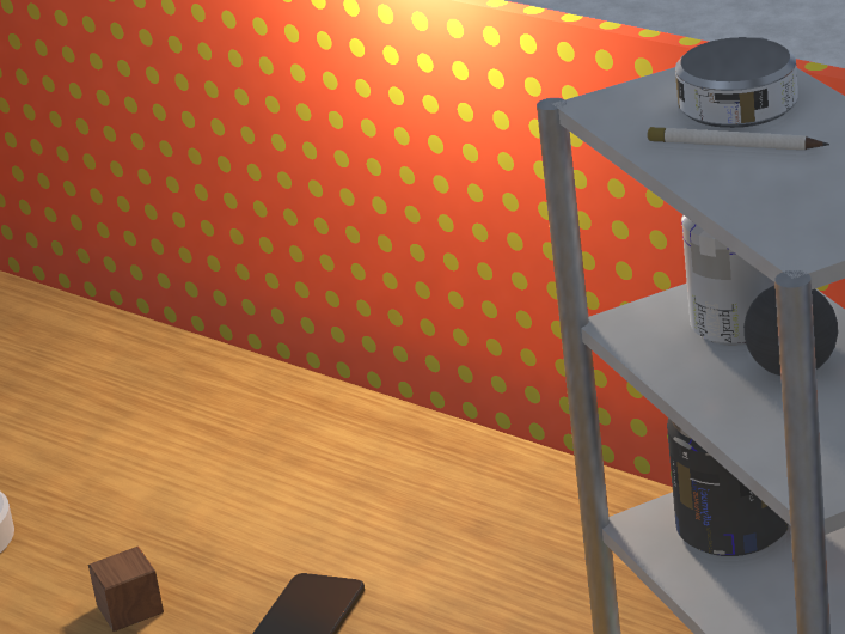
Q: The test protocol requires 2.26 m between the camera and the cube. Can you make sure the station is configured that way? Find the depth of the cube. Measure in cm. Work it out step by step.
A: Physical size ≈ 5.3 cm
Edges: (96, 599), (155, 577)
Size in pixels = √((155 - 96)² + (599 - 577)²) = 63 px
Focal length ≈ 2320 px
Distance = focal length × physical size / size in pixels = 2320 × 5.3 / 63 = 195.2 cm
